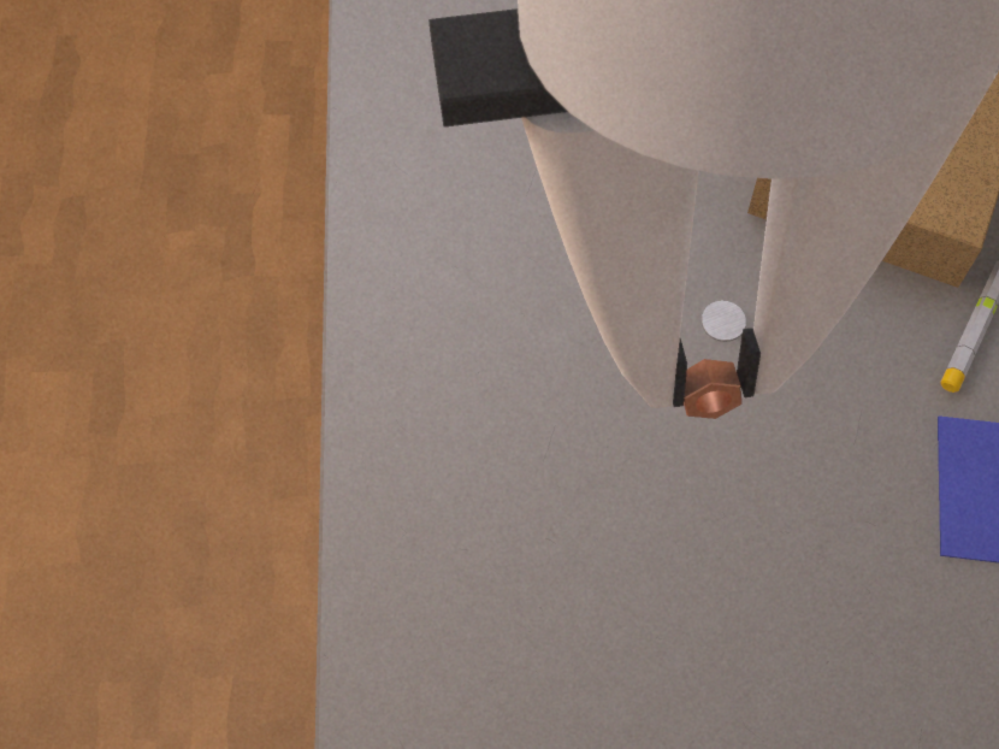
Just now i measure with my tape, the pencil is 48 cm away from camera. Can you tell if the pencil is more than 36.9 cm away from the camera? yes
